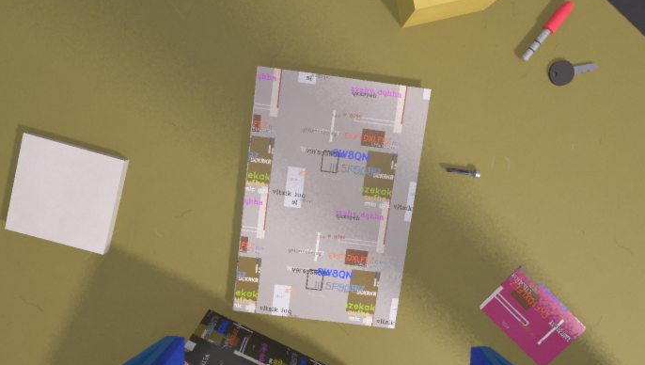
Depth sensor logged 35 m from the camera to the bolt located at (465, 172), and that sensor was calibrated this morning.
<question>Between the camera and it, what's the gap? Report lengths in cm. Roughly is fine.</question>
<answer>I think there's been a mix-up: it looks like 35 centimetres, not 35 m.</answer>
